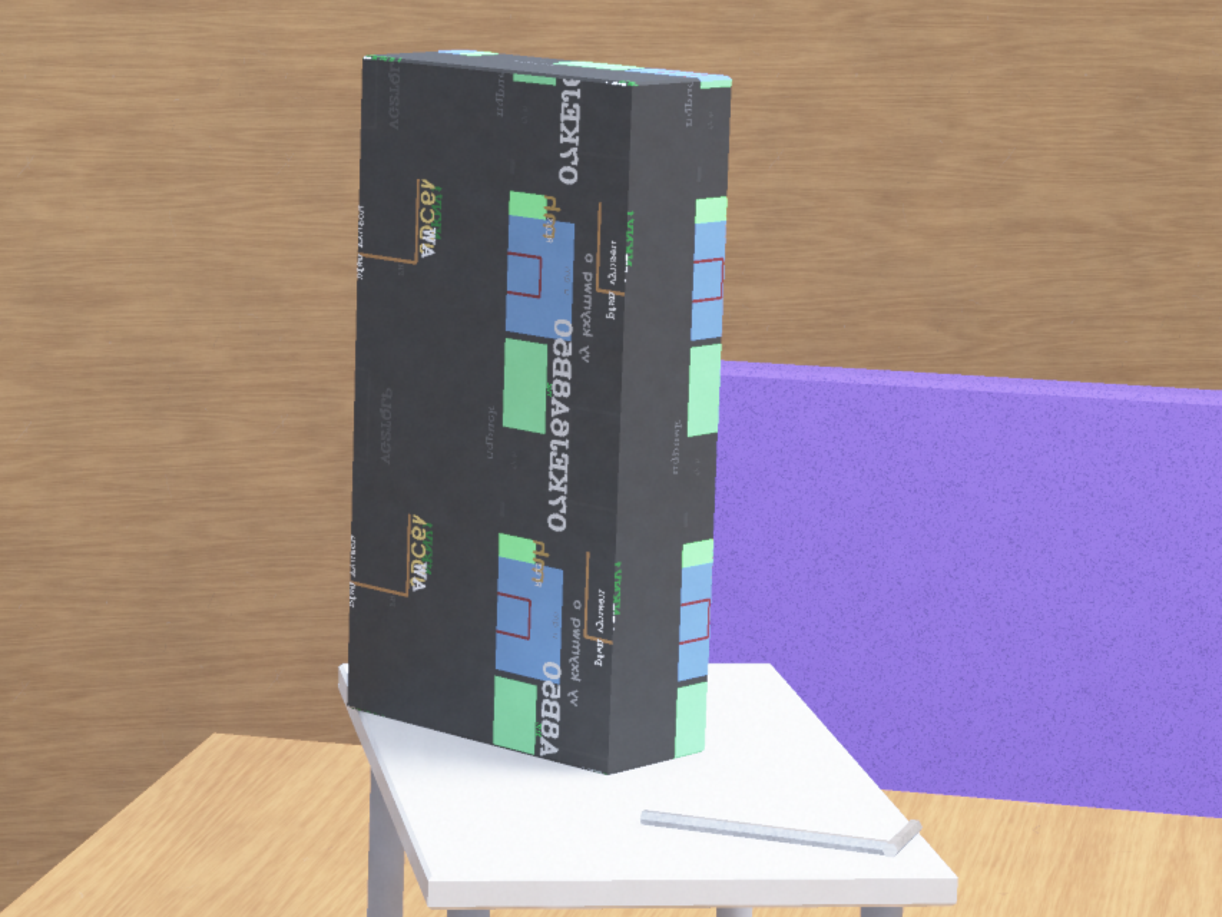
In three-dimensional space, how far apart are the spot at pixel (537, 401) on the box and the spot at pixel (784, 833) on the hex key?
13 cm

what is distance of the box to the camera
99.4 cm

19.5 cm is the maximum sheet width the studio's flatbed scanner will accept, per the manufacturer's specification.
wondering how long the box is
17.4 cm

